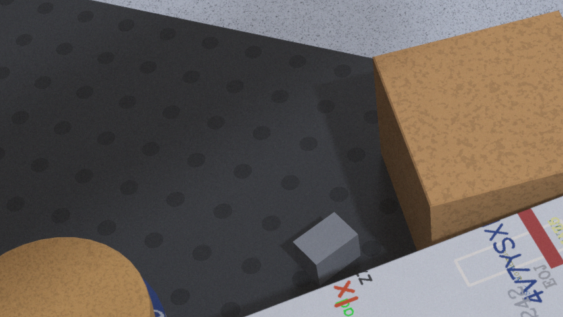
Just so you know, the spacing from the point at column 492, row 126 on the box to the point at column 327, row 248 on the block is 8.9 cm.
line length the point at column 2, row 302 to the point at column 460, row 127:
18.9 cm
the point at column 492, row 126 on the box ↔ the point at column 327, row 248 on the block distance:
8.9 cm
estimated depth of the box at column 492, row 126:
51.2 cm
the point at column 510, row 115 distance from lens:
51.5 cm
